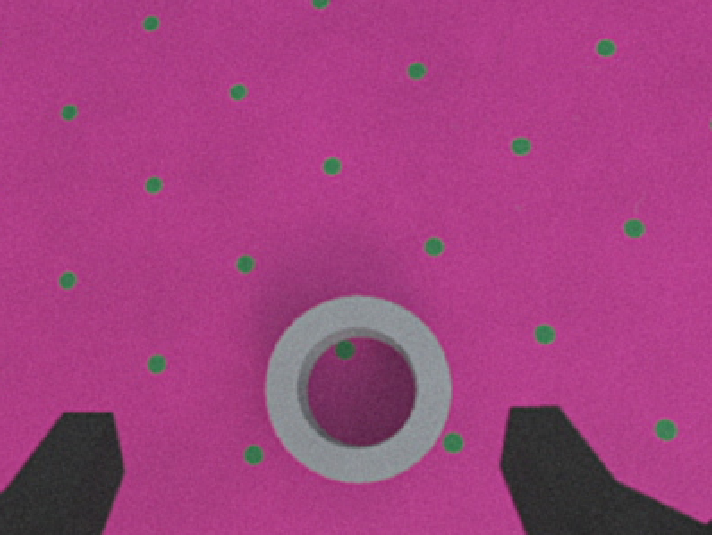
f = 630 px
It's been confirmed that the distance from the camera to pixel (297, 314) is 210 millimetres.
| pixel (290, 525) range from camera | 194 millimetres |
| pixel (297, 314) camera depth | 210 millimetres |
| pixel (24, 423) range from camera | 207 millimetres |
